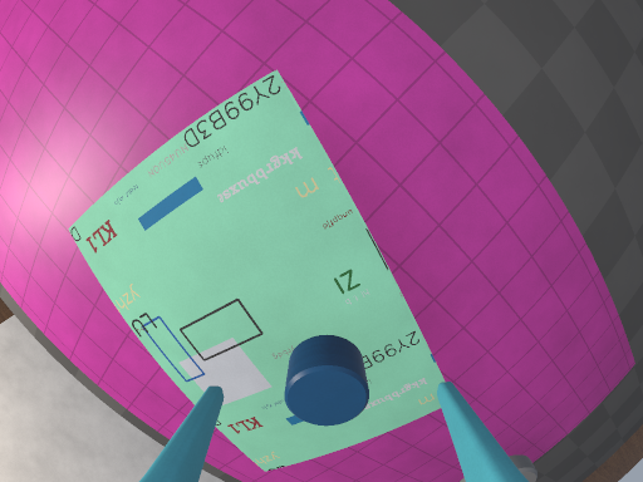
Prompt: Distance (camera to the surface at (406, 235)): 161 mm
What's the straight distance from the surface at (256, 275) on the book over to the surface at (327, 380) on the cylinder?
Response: I get 53 mm.

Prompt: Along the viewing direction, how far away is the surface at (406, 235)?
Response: 161 mm from the camera.

